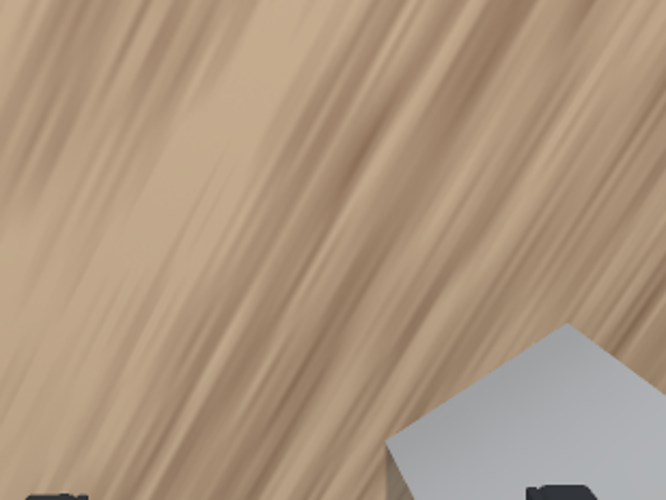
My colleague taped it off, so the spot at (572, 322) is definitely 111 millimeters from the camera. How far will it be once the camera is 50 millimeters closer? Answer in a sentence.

That would be 61 millimeters.

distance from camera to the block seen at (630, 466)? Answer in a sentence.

It's 83 millimeters away.

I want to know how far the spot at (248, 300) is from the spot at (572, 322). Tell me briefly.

51 millimeters

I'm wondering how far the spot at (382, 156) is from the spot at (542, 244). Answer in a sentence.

It comes to 29 millimeters.

